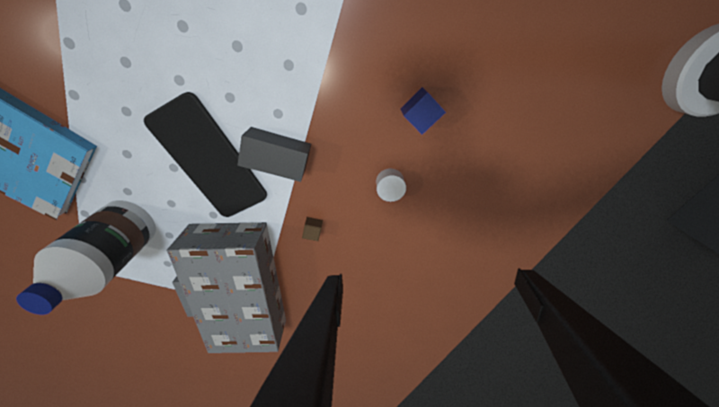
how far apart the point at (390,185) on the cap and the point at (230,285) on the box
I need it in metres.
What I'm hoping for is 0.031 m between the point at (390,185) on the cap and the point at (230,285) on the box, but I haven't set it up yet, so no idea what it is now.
roughly 0.24 m
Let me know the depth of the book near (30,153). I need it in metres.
roughly 0.362 m
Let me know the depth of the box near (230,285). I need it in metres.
roughly 0.405 m
